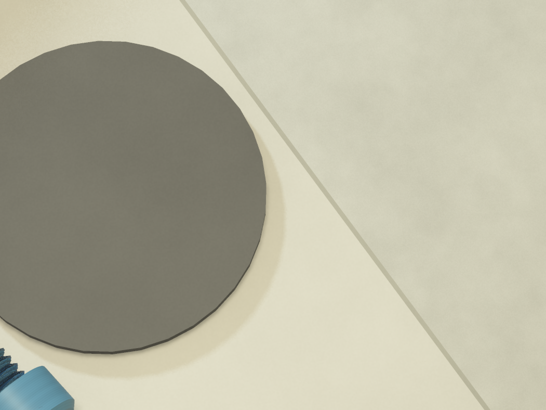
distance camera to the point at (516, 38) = 1389 millimeters.
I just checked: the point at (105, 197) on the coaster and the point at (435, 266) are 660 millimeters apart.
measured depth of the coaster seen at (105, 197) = 708 millimeters.
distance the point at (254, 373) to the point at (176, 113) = 89 millimeters.
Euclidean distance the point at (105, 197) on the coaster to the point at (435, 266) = 660 millimeters.
